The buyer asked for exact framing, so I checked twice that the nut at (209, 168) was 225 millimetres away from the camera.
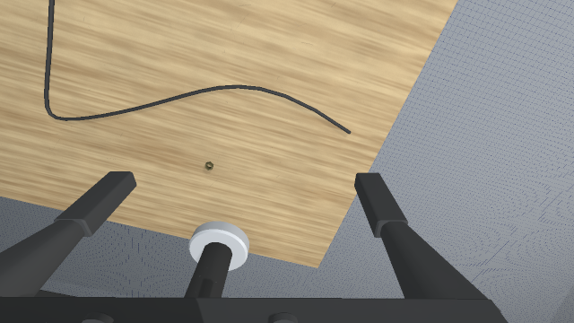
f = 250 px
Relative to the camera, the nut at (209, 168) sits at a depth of 225 millimetres.
